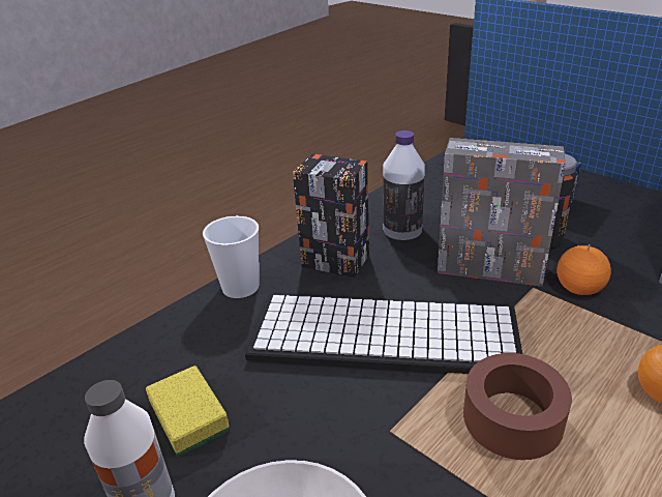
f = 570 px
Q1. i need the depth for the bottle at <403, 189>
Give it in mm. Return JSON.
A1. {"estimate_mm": 938}

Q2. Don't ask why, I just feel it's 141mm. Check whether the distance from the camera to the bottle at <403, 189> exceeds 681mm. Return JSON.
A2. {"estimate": true}

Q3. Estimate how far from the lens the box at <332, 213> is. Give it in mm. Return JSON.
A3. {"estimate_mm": 857}

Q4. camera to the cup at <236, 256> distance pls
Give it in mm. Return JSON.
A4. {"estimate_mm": 828}

